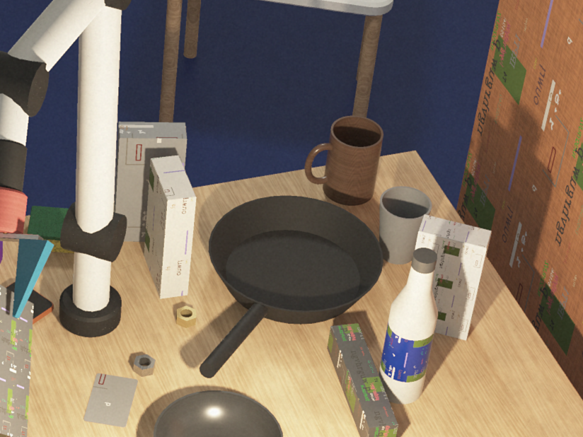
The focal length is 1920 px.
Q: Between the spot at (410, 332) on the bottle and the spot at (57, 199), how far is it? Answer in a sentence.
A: A straight line from the spot at (410, 332) on the bottle to the spot at (57, 199) would be 152 cm long.
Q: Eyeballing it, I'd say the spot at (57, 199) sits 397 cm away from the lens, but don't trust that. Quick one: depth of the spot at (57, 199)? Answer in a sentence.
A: In camera coordinates, the spot at (57, 199) has a depth of 378 cm.
